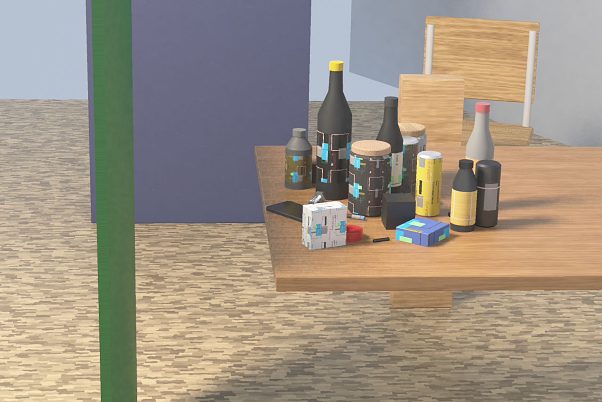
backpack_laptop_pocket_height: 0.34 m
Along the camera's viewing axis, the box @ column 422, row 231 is 2.61 m out.
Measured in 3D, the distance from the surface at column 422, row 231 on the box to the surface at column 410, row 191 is 0.35 m.
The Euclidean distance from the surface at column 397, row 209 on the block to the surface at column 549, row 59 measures 4.1 m.
